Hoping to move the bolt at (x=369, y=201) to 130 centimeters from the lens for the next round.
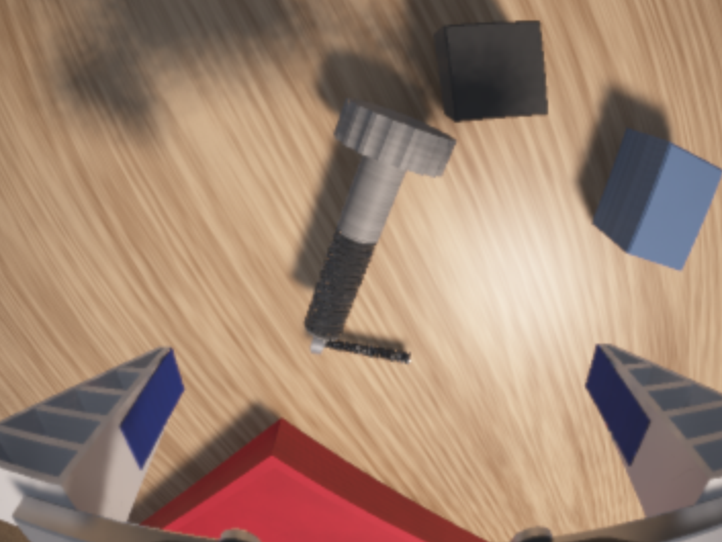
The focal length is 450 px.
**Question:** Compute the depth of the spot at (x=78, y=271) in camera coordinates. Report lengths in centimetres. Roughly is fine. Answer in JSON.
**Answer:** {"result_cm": 19}

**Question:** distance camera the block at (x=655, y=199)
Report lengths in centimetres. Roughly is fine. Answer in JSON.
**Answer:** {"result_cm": 13}

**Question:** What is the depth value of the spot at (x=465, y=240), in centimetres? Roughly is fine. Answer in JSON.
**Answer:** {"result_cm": 17}

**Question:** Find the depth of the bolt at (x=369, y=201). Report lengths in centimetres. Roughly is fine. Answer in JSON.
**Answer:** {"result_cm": 14}

